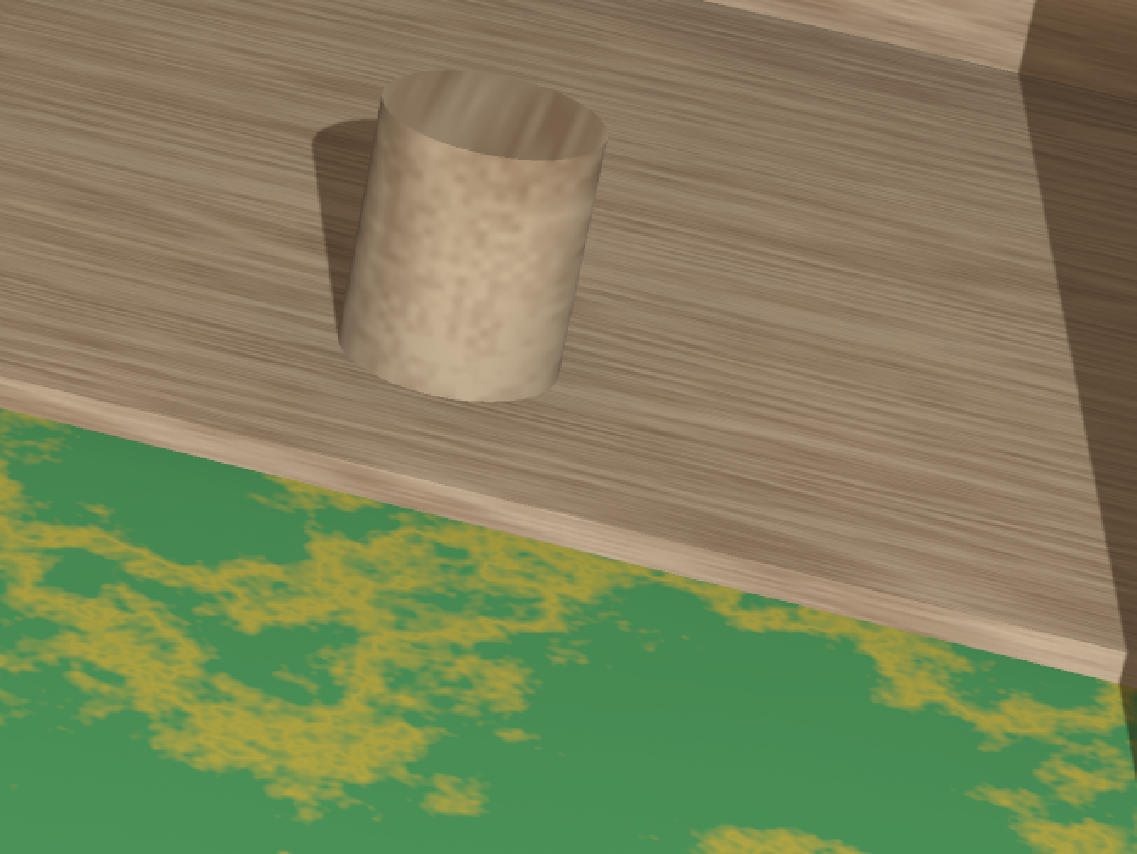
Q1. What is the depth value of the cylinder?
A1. 89.3 centimetres.

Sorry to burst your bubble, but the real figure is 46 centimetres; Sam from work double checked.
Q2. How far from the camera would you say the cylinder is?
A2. 46 centimetres.

